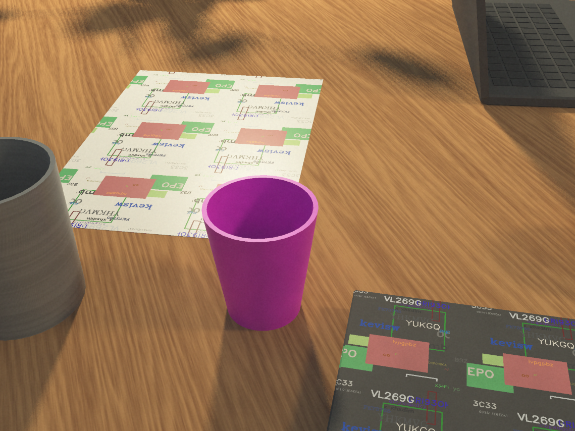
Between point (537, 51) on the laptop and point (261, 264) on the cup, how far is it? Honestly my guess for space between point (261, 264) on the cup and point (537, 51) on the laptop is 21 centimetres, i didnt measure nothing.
They're about 53.1 centimetres apart.
